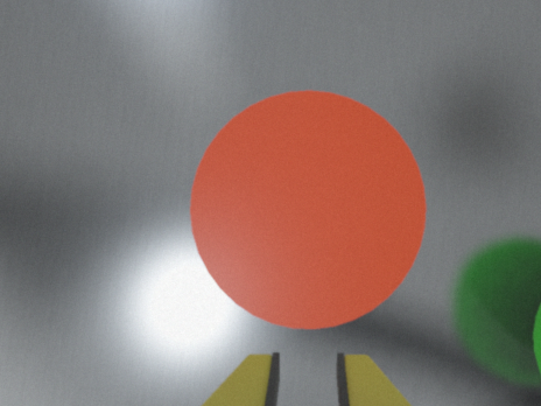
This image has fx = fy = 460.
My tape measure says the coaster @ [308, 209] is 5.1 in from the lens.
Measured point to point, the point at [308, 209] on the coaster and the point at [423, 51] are 2.3 in apart.
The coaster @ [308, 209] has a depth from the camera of 5.1 in.
